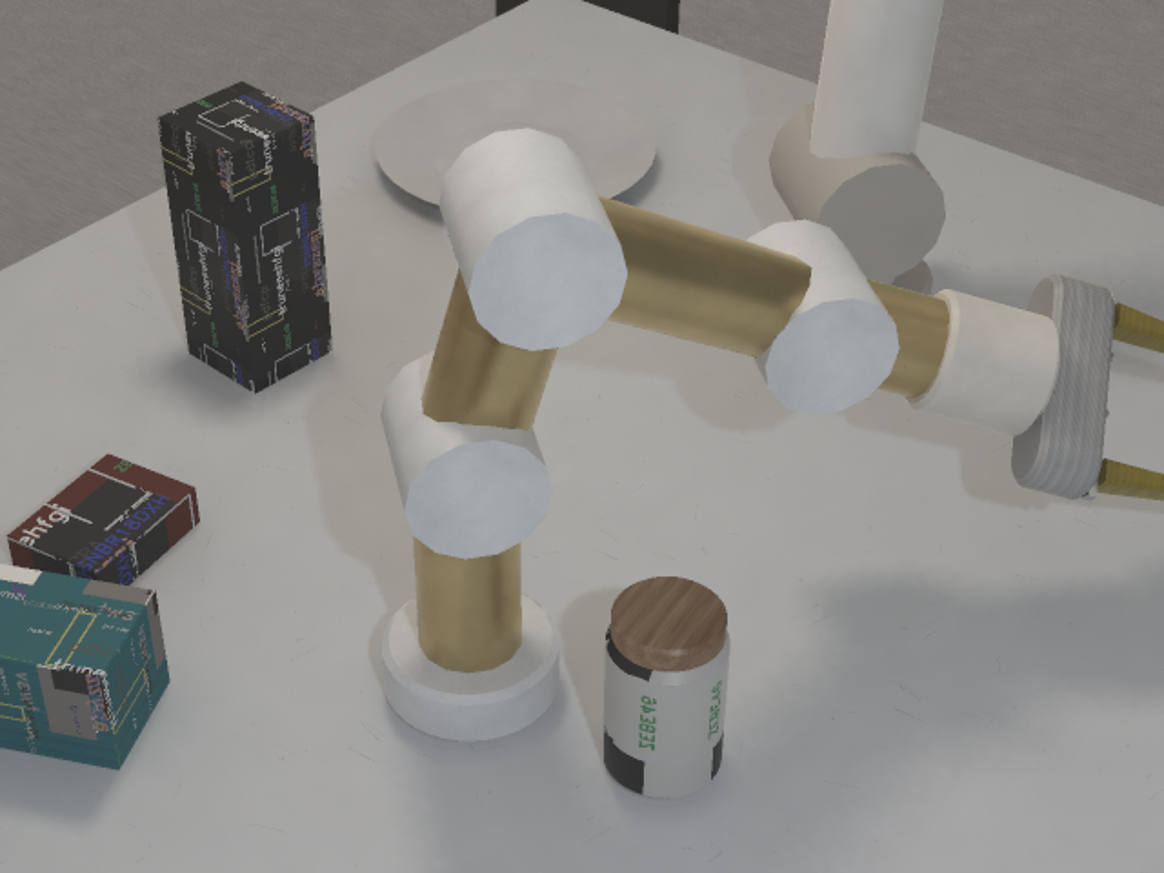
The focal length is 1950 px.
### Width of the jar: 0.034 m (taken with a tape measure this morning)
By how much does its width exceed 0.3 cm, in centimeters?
That comes to 3.1 cm.

